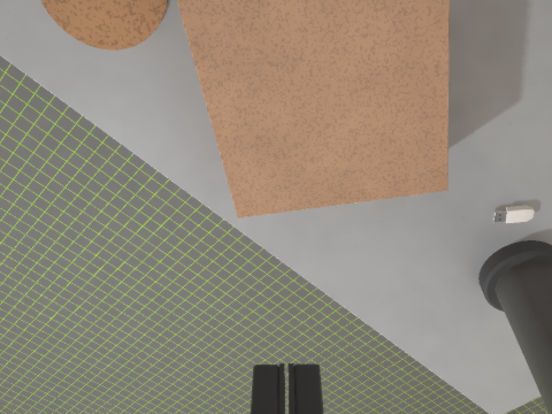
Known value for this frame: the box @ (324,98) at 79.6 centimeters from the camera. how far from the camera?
79.6 centimeters
